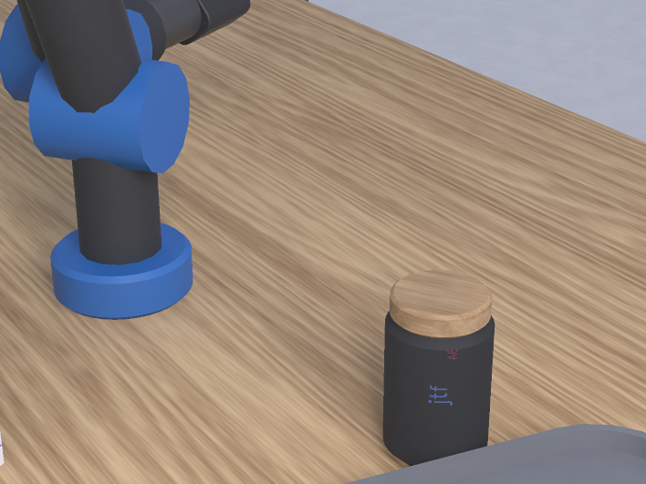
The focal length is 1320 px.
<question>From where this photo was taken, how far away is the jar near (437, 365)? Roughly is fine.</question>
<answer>approx. 75 centimetres</answer>
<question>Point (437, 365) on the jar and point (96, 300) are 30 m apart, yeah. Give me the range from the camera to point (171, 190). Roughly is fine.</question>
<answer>approx. 115 centimetres</answer>
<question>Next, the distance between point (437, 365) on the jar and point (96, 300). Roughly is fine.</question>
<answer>Roughly 30 centimetres. The 30 m figure must have the wrong number or unit.</answer>
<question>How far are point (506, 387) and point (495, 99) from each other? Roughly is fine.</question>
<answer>approx. 55 centimetres</answer>
